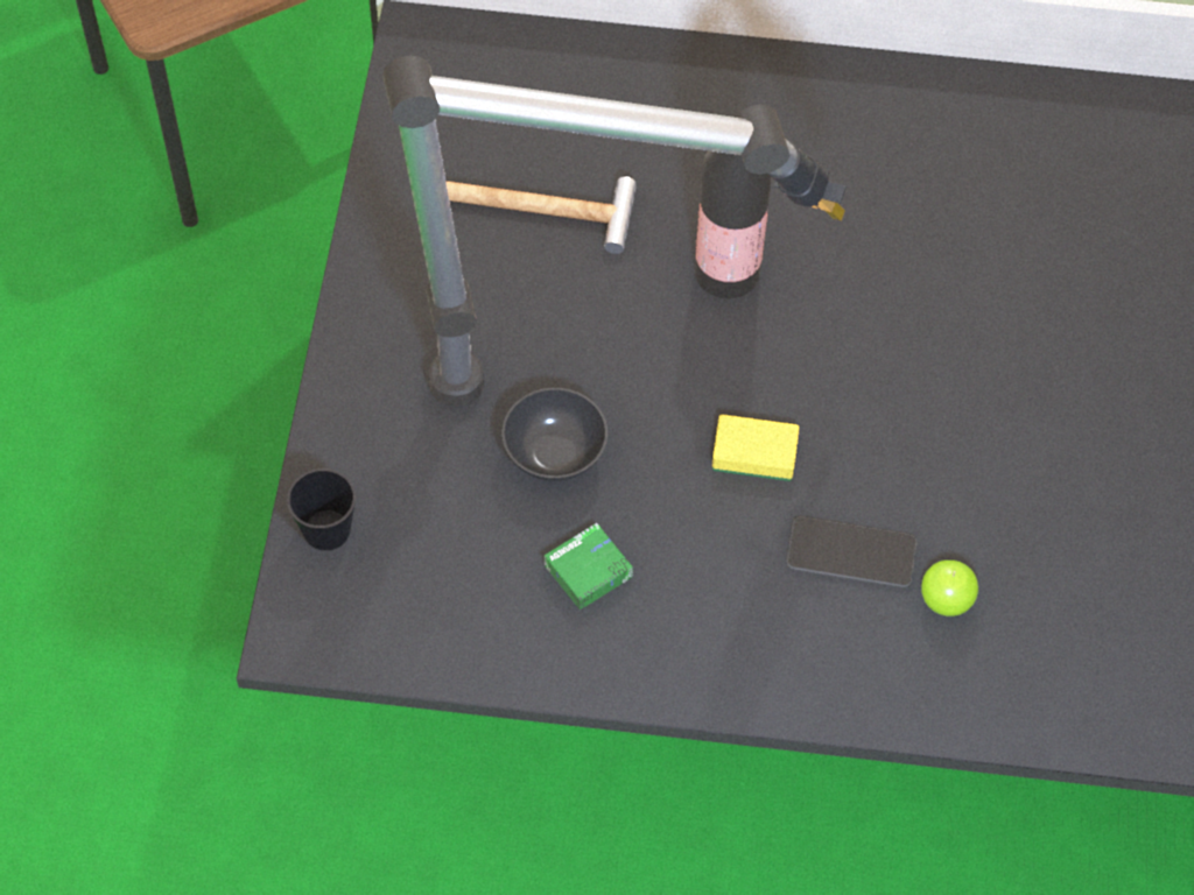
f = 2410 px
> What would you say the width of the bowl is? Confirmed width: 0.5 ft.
0.5 ft
